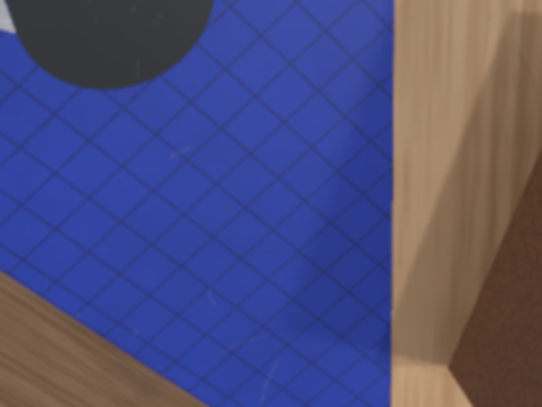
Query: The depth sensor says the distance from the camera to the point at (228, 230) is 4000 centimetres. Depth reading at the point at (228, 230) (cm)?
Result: 4000 centimetres can't be right. It looks like about 40.2 centimetres.
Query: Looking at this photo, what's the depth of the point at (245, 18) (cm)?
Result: 36.2 centimetres
